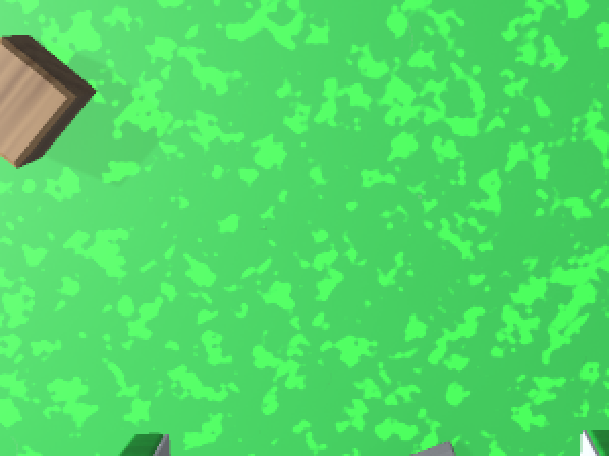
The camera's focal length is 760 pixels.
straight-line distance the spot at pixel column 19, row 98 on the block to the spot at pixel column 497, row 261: 137 mm.
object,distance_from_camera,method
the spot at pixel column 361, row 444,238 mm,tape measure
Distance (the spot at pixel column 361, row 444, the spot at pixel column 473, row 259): 68 mm.
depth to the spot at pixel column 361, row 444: 238 mm.
